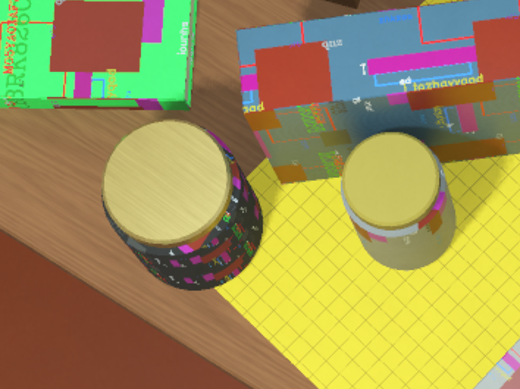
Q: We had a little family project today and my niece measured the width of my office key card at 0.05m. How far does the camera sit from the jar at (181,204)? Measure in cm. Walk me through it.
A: True span ≈ 8.6 cm
Opposite edges: (127, 245), (237, 163)
Span in pixels = √((237 − 127)² + (245 − 163)²) = 137 px
Focal length ≈ 2680 px
Depth = focal length × true span ÷ span in pixels = 2680 × 8.6 ÷ 137 = 168.2 cm
